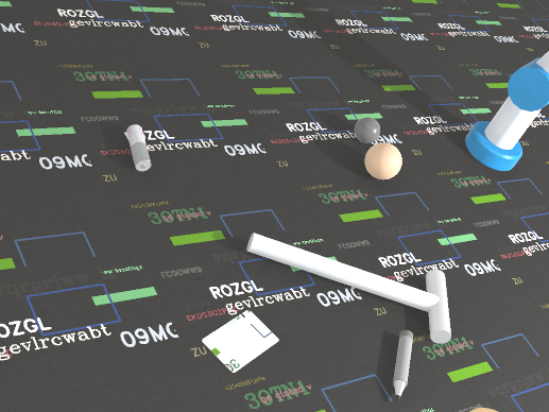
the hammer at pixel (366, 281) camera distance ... 118.1 centimeters
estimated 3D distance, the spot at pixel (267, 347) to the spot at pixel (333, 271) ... 16.1 centimeters
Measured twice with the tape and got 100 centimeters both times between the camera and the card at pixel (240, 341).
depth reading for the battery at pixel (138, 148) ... 113.5 centimeters
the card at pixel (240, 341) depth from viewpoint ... 100 centimeters
